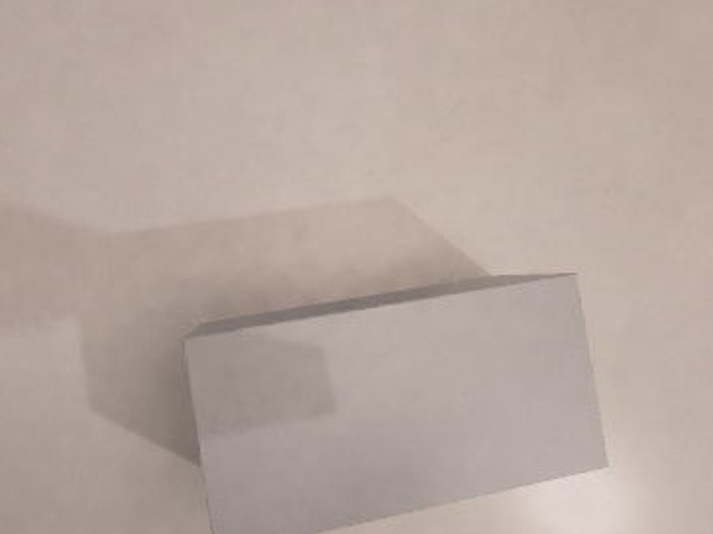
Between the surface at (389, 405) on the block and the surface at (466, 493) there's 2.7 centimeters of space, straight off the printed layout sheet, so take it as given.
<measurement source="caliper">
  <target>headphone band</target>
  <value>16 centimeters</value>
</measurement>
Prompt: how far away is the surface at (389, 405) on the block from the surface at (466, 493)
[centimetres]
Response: 2.7 cm

